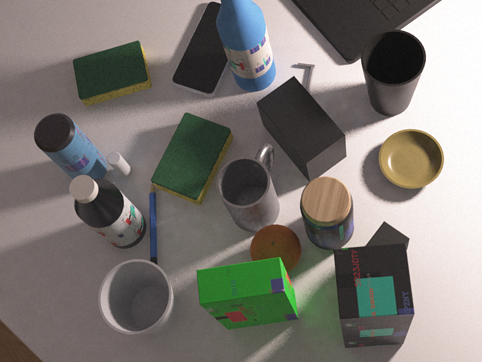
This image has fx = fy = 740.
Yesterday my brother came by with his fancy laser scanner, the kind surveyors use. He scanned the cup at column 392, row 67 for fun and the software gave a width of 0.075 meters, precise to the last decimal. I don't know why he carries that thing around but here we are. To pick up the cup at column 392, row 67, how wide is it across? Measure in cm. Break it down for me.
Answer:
True size = 7.5 cm (given)
Answer: 7.5 cm
